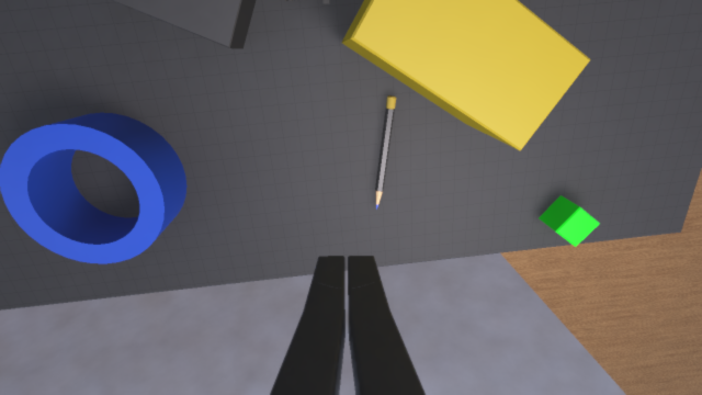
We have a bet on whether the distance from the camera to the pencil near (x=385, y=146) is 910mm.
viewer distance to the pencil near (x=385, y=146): 303mm
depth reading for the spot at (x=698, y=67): 306mm
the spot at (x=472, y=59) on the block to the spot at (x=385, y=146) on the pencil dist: 117mm
